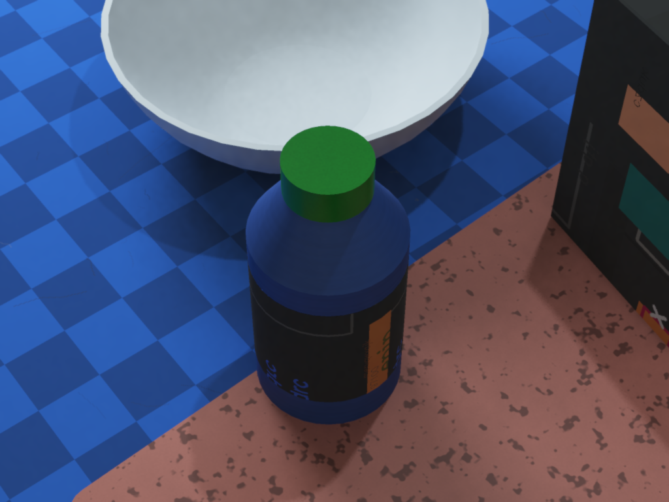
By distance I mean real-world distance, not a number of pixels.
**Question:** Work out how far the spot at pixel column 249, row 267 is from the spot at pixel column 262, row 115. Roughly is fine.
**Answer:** roughly 15cm

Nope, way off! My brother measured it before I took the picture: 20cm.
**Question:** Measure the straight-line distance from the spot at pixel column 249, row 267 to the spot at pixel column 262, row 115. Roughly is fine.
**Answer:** 20cm

